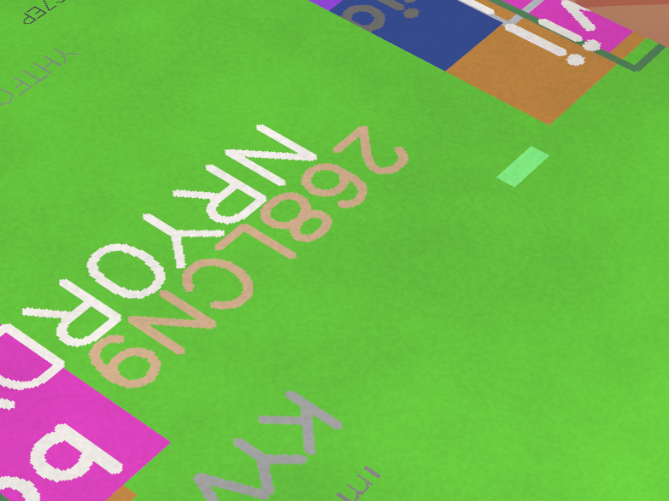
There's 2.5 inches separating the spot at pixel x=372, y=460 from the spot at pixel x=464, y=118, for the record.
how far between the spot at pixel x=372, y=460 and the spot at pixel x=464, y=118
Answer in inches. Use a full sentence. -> As the crow flies, the spot at pixel x=372, y=460 to the spot at pixel x=464, y=118 is 2.5 inches.
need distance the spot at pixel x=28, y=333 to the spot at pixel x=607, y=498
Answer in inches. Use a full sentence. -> Measured in 3D, the distance from the spot at pixel x=28, y=333 to the spot at pixel x=607, y=498 is 3.1 inches.
